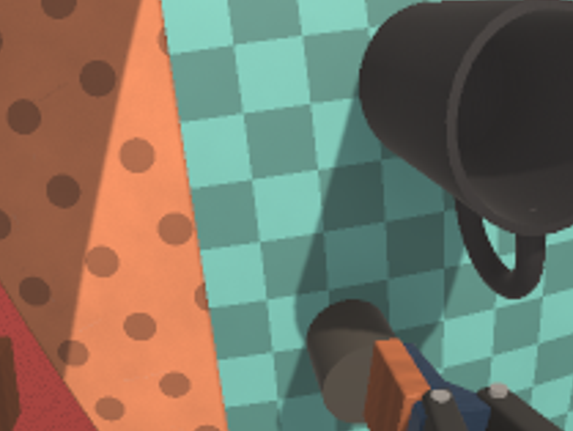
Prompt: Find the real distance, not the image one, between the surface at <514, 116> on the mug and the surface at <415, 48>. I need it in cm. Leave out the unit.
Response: 7.1

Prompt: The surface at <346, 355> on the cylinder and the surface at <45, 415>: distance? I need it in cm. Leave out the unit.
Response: 108.7

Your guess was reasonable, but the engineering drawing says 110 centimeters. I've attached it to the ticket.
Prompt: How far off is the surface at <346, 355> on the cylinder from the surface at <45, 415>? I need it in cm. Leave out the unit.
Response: 110

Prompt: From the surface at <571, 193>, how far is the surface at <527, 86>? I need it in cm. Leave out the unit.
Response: 6.1

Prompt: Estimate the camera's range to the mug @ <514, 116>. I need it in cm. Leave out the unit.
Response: 23.2

